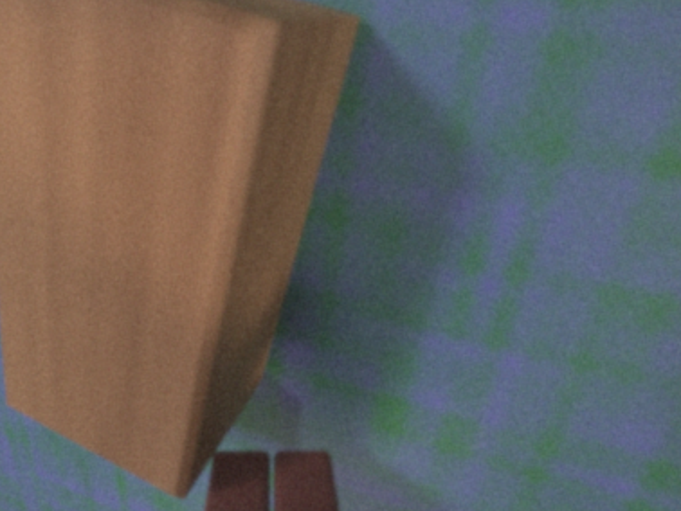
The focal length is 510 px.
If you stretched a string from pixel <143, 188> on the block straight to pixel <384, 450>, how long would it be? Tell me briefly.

About 6.7 cm, straight-line.

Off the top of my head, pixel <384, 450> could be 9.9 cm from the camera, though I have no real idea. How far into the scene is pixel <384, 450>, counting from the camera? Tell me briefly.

Roughly 9.3 cm from the viewpoint.

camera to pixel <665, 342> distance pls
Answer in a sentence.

Its depth is about 7.1 cm.

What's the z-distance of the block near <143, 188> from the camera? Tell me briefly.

Approximately 4.8 cm.

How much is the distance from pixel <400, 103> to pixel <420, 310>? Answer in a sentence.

It's about 3.1 cm.

